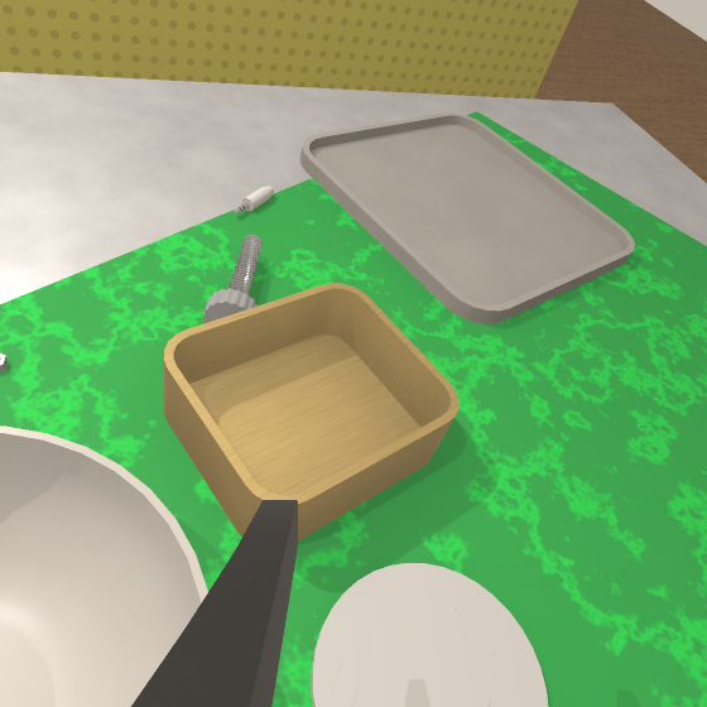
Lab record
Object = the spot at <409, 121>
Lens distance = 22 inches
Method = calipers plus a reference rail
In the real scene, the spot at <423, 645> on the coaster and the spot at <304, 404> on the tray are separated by 5.1 inches, point to point.
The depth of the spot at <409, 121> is 22 inches.
